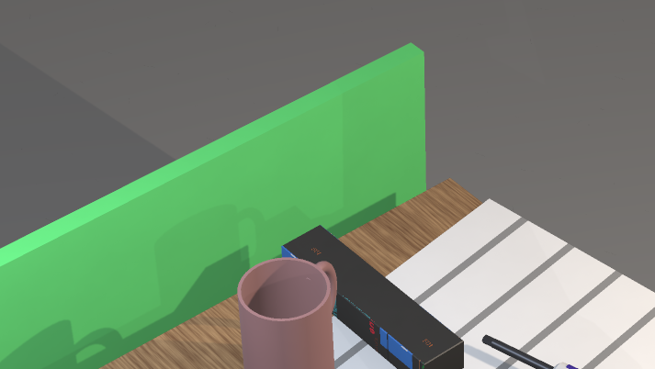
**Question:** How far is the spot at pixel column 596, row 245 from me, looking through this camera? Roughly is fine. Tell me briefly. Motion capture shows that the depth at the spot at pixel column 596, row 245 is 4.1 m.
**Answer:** The z-distance from the camera to the spot at pixel column 596, row 245 is 4.1 m.

